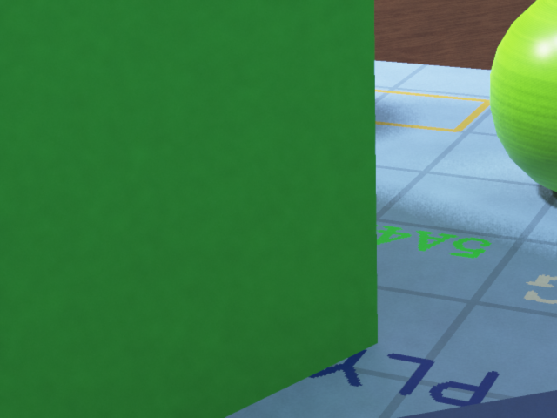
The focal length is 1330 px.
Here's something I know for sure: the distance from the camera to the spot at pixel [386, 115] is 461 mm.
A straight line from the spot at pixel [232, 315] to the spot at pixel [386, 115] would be 208 mm long.
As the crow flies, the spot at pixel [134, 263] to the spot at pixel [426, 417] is 60 mm.
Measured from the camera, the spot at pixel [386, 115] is 461 mm away.
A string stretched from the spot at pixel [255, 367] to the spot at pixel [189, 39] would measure 72 mm.
